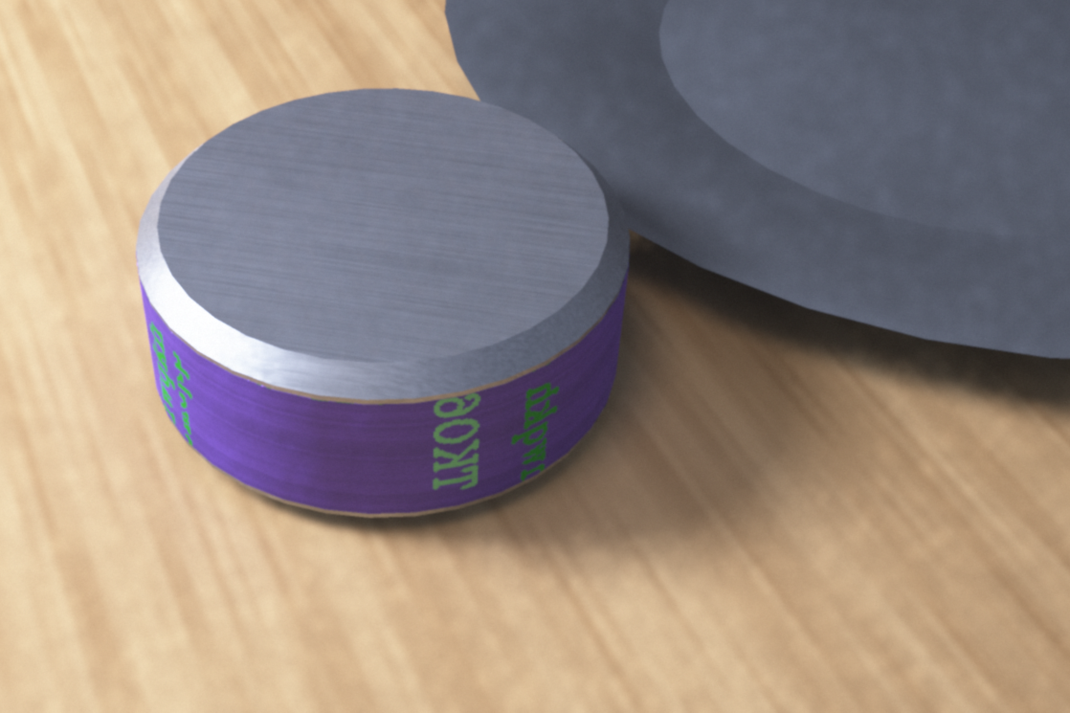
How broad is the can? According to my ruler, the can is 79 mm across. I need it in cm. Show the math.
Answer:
True size = 7.9 cm (given)
Answer: 7.9 cm
